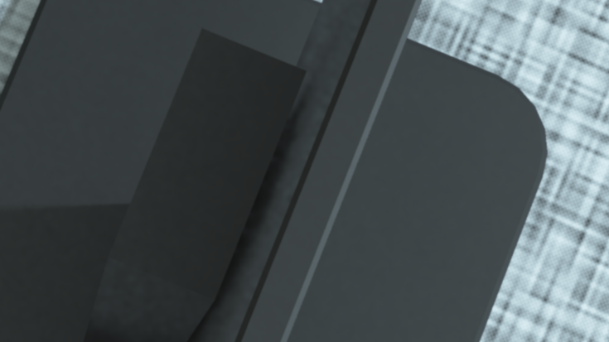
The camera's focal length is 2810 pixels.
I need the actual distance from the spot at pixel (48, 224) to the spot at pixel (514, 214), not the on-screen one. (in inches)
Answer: They're about 5.8 in apart.
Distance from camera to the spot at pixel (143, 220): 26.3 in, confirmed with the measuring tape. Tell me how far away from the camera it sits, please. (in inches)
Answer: You said it's 26.3 in.
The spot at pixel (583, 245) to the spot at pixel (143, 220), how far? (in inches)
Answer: I get 13.8 in.
